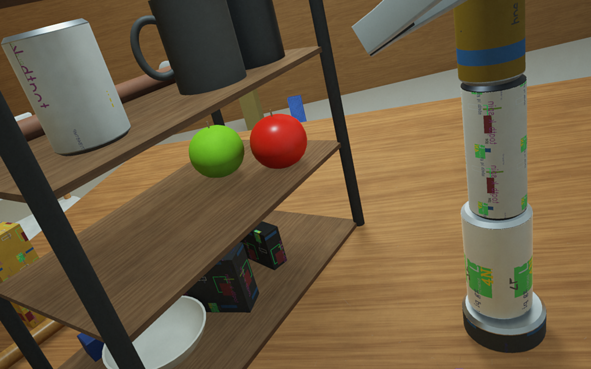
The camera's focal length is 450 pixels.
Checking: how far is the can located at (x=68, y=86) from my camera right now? It's about 38.6 cm away.
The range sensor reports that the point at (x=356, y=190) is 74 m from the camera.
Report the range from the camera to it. Roughly 73.9 cm. The 74 m figure must have the wrong number or unit.
